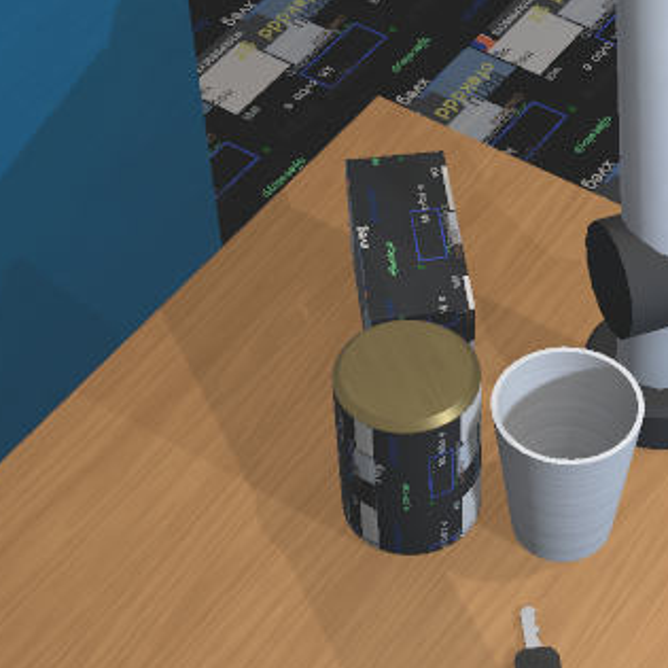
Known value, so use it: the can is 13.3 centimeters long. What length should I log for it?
13.3 centimeters

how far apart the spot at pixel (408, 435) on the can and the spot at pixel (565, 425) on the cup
12 centimeters

